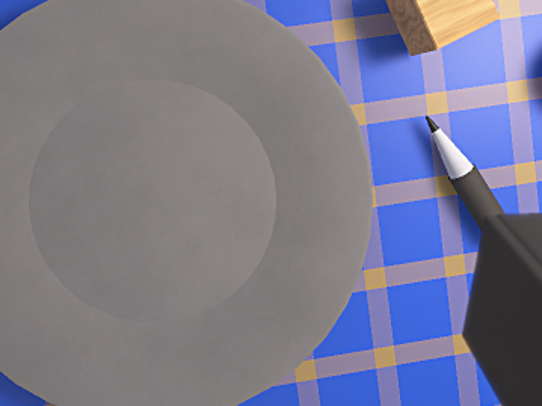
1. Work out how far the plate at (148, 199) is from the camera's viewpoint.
32.8 cm.
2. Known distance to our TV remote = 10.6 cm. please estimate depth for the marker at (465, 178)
33.6 cm.
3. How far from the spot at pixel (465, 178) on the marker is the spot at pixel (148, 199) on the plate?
18.4 cm.
